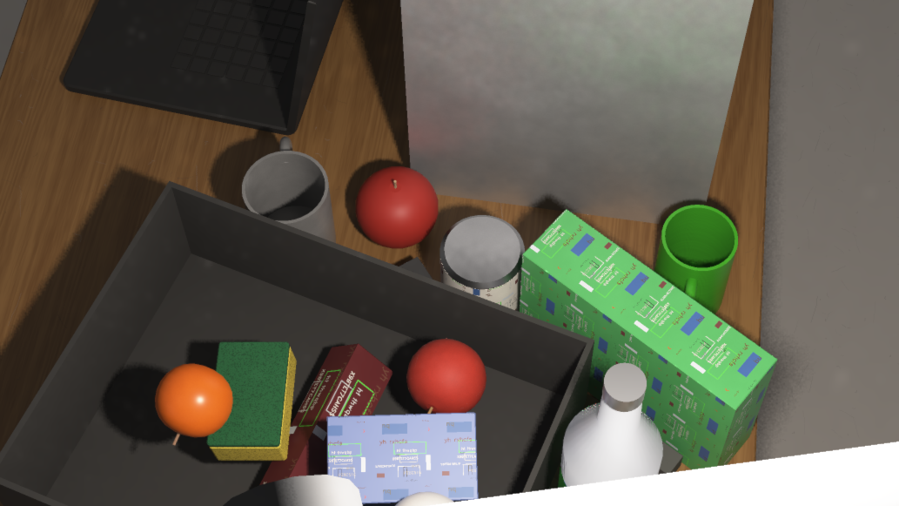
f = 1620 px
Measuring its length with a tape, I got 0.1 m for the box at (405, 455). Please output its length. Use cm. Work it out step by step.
Physical span = 10.0 cm (given)
Answer: 10.0 cm
